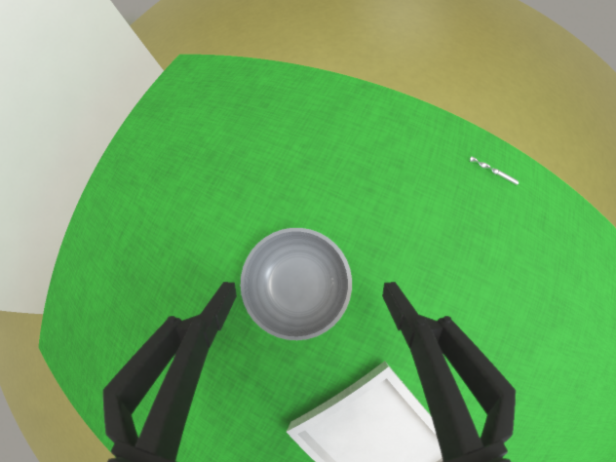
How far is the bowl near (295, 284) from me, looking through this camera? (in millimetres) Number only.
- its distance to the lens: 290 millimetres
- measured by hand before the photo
290
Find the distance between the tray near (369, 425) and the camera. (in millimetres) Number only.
235
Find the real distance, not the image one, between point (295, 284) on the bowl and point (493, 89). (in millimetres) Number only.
2631
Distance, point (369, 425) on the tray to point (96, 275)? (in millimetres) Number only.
499
